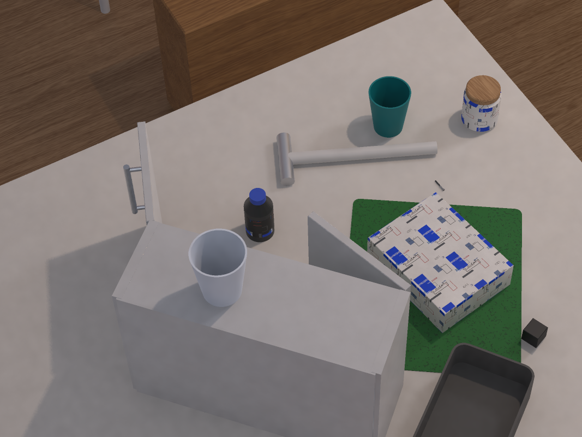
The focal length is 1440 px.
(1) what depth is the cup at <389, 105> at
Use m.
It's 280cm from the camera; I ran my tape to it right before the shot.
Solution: 2.8 m
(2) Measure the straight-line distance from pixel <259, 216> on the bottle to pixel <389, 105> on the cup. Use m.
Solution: About 0.39 m
